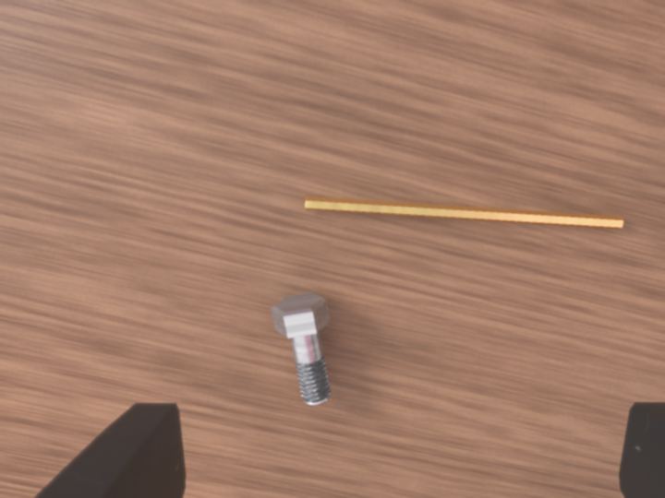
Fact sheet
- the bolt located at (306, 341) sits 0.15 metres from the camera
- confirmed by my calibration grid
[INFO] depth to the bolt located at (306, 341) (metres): 0.15
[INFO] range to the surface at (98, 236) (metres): 0.15
